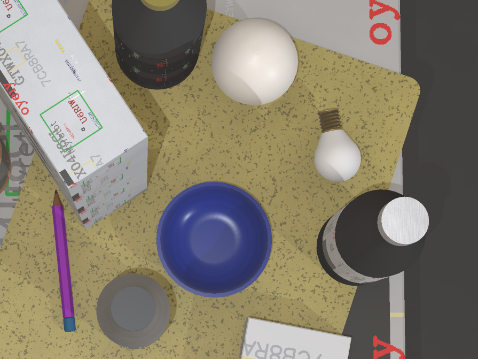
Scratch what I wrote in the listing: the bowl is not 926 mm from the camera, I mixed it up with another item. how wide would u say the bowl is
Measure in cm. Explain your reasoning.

Distance from the camera: about 117.2 cm
Endpoints: (156, 239), (271, 239)
Apparent span = 271 - 156 = 115 px
Focal length: about 1530 px
True span = distance from the camera * apparent span / focal length = 117.2 * 115 / 1530 = 8.8 cm
